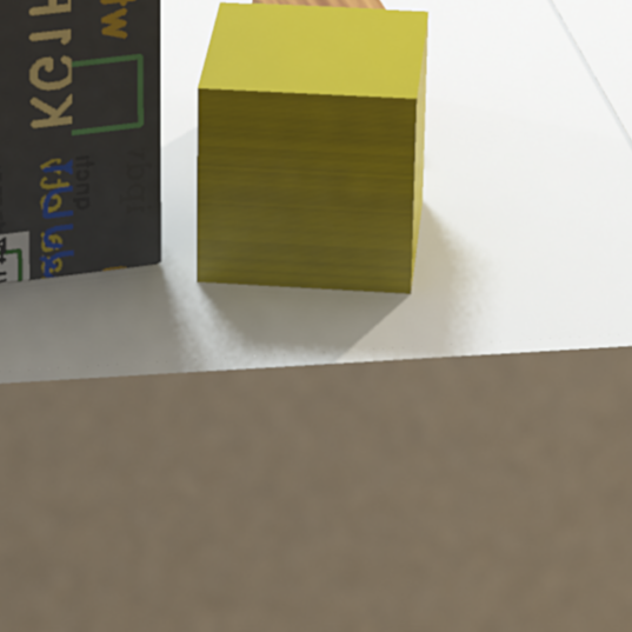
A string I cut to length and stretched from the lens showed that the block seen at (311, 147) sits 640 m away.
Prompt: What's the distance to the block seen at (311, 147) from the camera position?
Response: Roughly 640 mm. The 640 m figure must have the wrong number or unit.

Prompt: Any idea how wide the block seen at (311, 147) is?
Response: 38 mm

